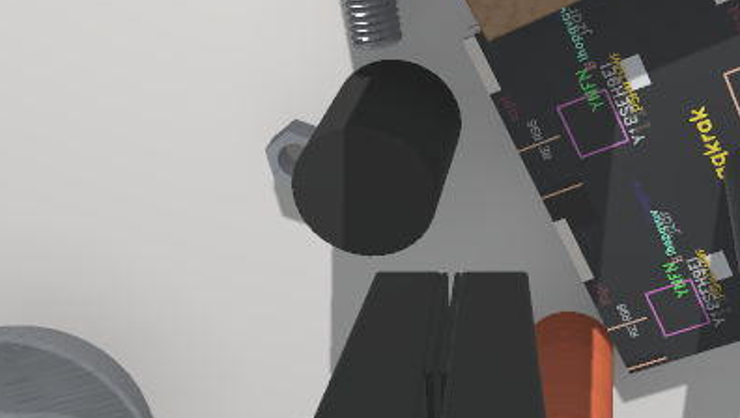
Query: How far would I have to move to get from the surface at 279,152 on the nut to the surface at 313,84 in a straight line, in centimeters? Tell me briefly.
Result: approx 2.5 centimeters
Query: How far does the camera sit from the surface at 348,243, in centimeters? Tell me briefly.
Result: About 32.6 centimeters.
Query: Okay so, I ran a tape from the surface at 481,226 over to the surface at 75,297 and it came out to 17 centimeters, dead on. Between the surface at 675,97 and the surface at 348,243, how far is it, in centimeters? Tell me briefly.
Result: I get 11.7 centimeters.
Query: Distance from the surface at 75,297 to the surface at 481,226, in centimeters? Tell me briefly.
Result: It's 17 centimeters, as stated.
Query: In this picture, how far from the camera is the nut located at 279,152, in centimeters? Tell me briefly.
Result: That's 38.7 centimeters.
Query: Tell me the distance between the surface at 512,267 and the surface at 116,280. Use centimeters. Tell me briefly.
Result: It comes to 15.9 centimeters.
